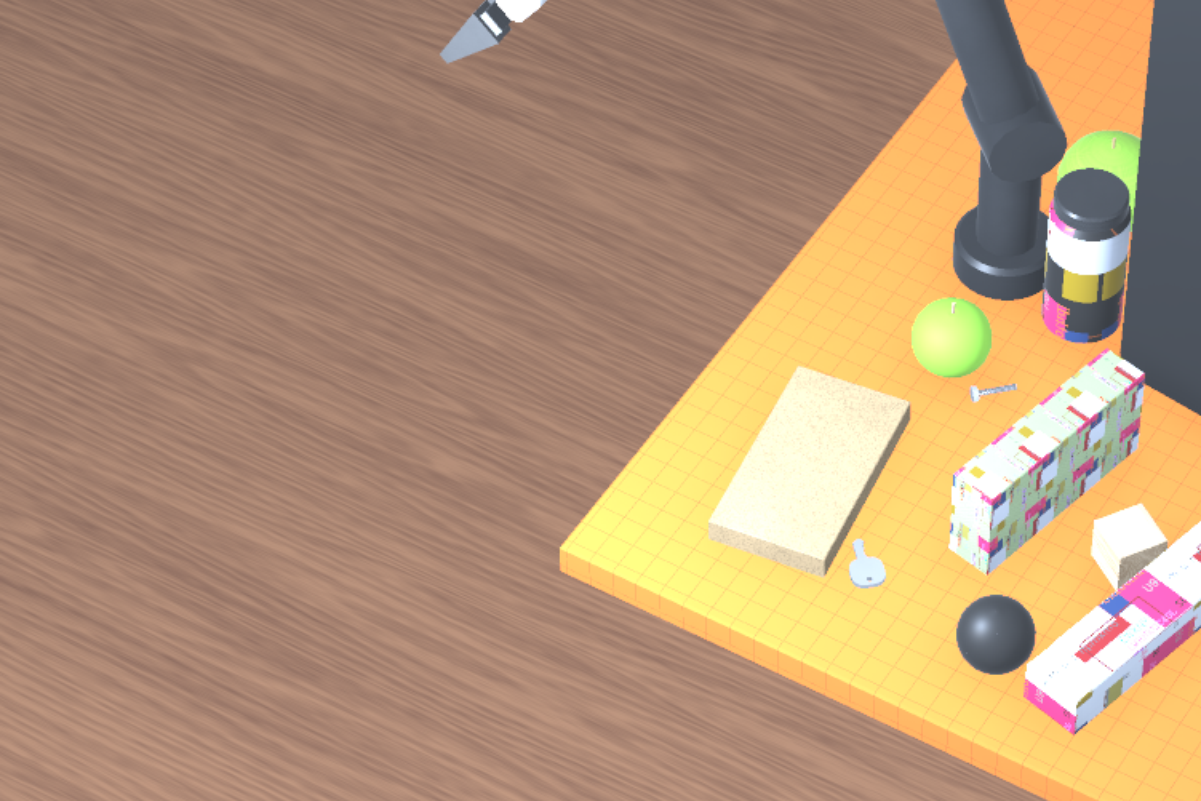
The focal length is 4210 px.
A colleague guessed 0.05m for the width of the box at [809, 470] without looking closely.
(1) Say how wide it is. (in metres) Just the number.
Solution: 0.1
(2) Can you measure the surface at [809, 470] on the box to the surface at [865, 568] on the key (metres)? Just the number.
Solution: 0.09
